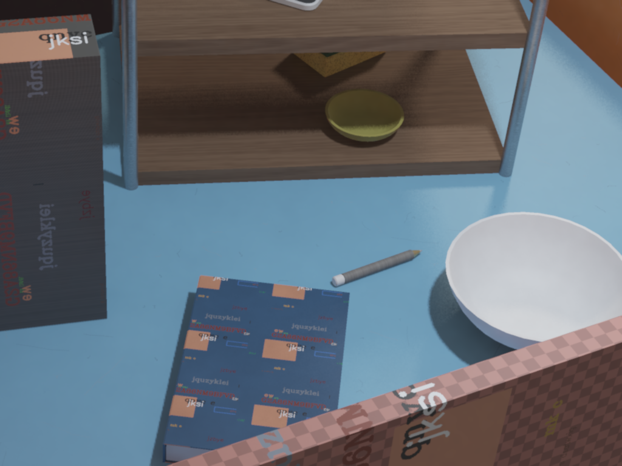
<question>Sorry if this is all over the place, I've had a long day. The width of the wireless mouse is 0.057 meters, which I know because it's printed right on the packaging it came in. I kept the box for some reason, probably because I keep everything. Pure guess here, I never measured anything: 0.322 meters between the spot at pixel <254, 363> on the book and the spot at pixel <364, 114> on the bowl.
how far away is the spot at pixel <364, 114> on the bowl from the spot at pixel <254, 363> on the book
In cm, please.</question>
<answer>Around 37.6 cm.</answer>
